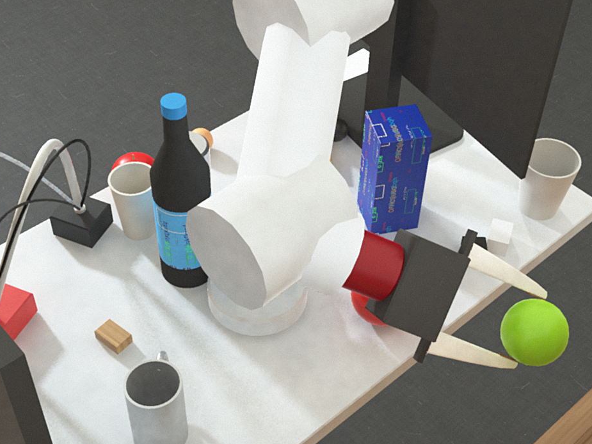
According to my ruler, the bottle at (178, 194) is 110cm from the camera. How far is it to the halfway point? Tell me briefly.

It works out to 55cm.

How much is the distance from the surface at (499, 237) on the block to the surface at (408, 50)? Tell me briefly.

It comes to 30cm.

